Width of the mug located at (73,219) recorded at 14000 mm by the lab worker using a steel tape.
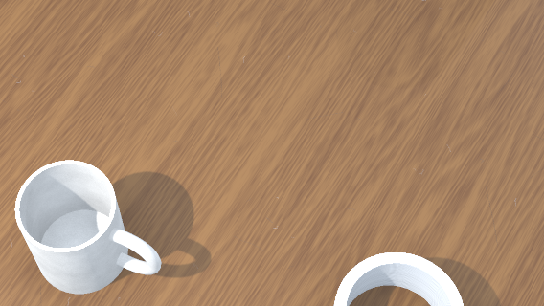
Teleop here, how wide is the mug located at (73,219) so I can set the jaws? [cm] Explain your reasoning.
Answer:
14000 mm can't be right, so I'll go by the picture.
Distance: about 76.7 cm
Opposite edges: (37, 261), (118, 207)
Size in the image = sqrt((118 - 37)^2 + (261 - 207)^2) = 97 px
Focal length: about 1070 px
Real size = distance * size in the image / focal length = 76.7 * 97 / 1070 = 7.0 cm
